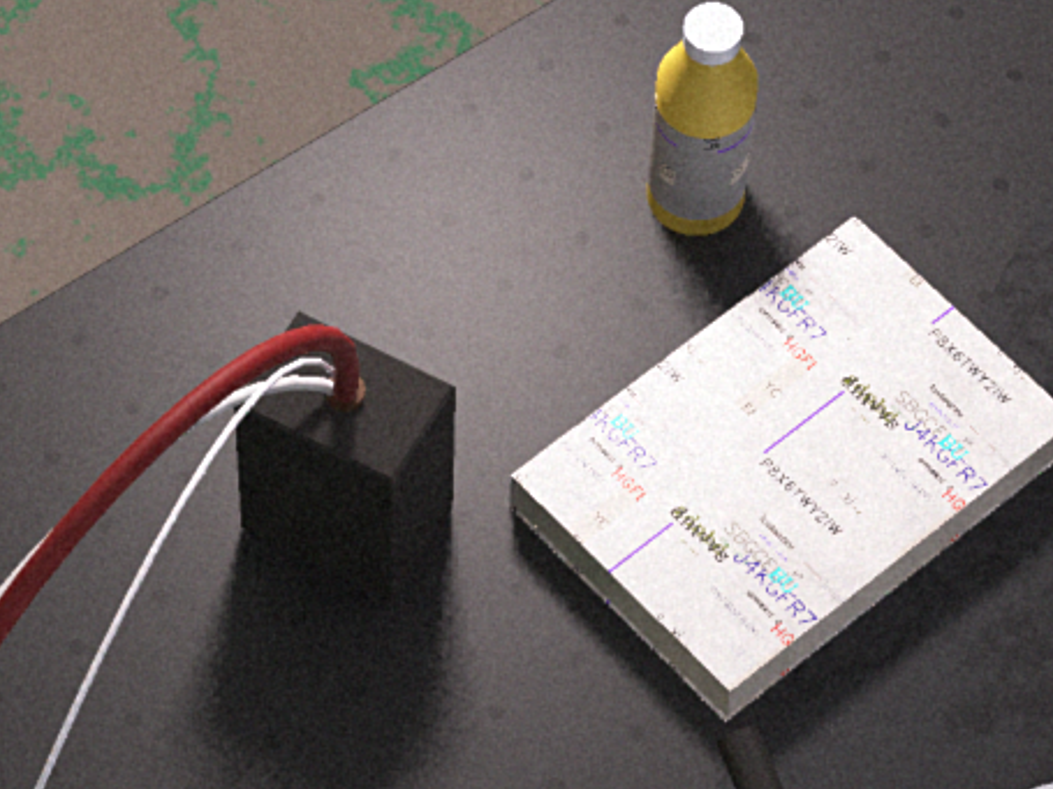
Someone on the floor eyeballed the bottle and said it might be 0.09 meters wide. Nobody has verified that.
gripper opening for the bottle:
0.05 meters.
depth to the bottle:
2.41 meters.
